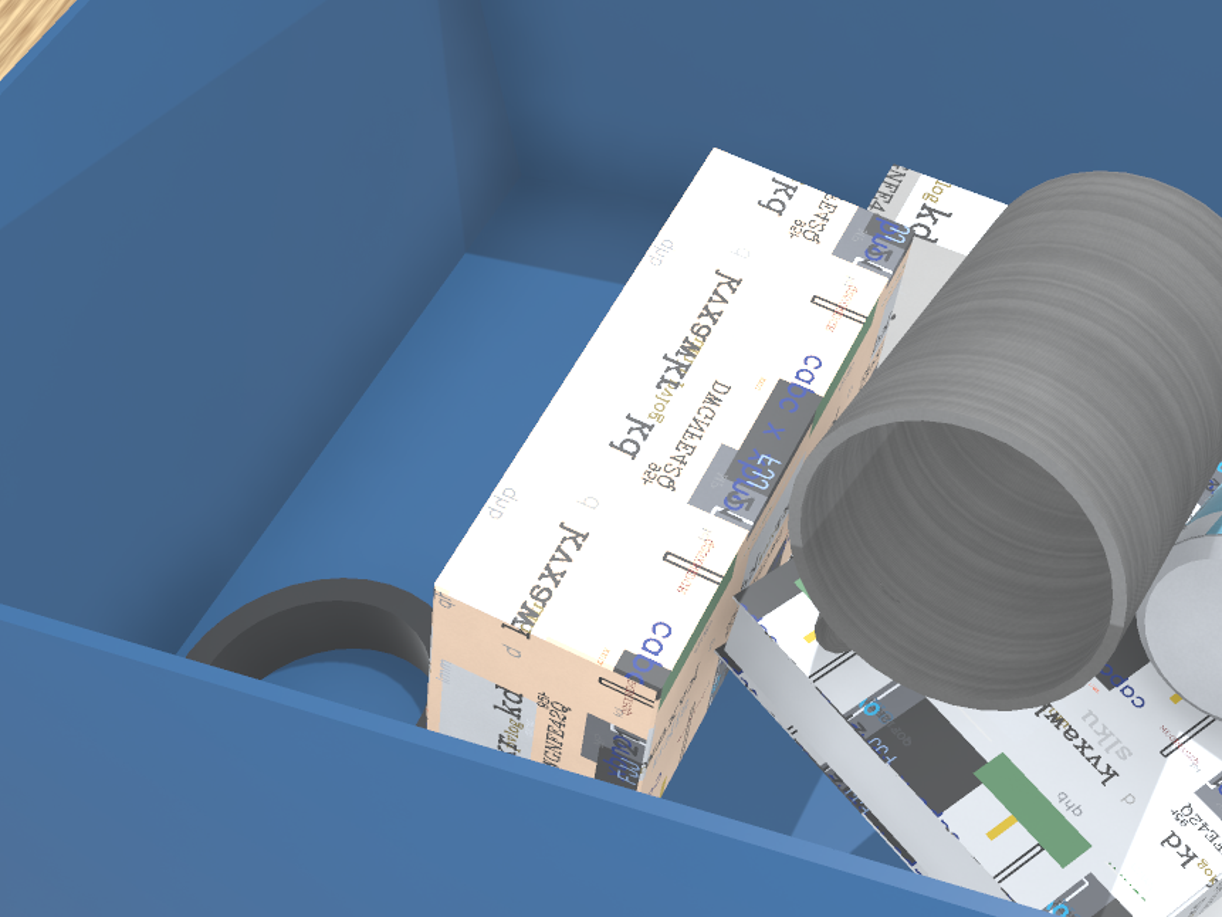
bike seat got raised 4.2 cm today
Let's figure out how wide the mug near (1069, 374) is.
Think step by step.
Distance from the camera ≈ 55.1 cm
Edge pixels: (887, 354), (1185, 522)
Span in pixels = √((1185 − 887)² + (522 − 354)²) = 342 px
Focal length ≈ 2520 px
Physical span = distance from the camera × span in pixels ÷ focal length = 55.1 × 342 ÷ 2520 = 7.5 cm
